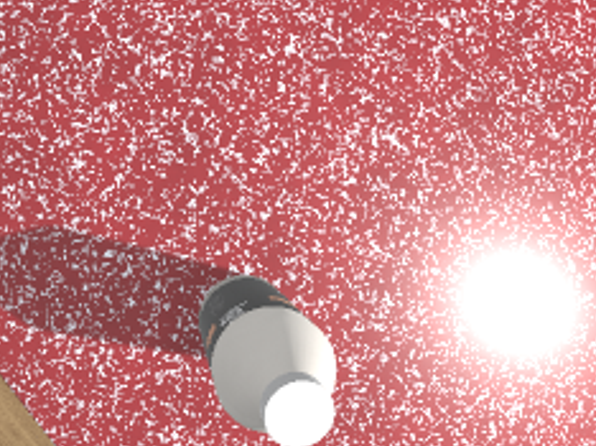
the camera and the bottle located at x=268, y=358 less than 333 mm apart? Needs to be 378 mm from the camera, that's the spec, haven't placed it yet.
Yes
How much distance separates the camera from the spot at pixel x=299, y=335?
305 mm
